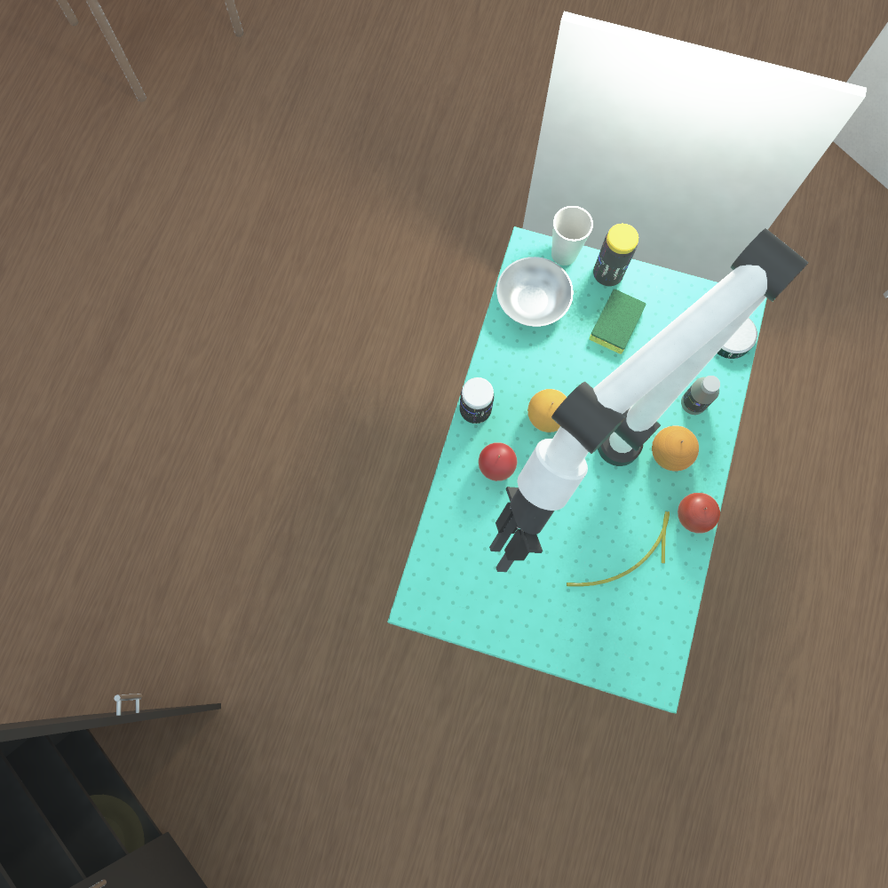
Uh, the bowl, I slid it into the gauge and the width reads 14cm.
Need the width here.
No need to estimate: it's 14cm.
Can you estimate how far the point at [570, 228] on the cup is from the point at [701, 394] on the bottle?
I get 40cm.
